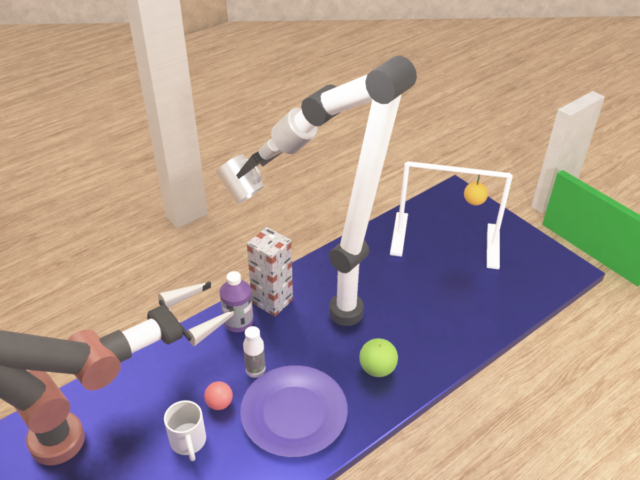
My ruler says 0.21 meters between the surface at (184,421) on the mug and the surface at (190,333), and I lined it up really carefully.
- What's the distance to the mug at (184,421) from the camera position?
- Approx. 1.68 meters
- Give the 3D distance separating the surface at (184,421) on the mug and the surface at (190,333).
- 0.21 meters
